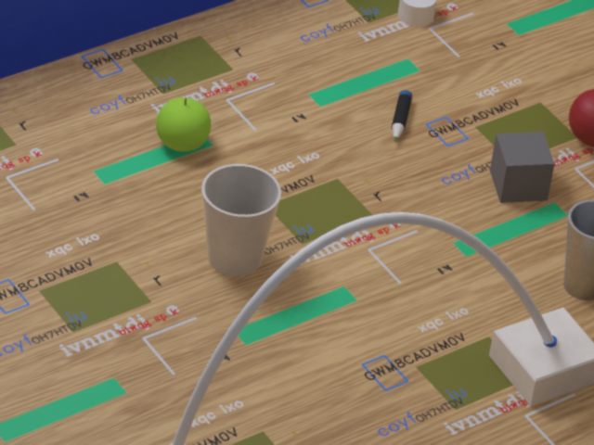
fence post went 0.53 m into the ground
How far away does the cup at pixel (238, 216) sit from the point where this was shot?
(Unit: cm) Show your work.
Physical size ≈ 12.1 cm
Edges: (241, 164), (241, 274)
Apparent size = 274 - 164 = 110 px
Focal length ≈ 2960 px
Depth = focal length · physical size / apparent size = 2960 · 12.1 / 110 = 325.6 cm
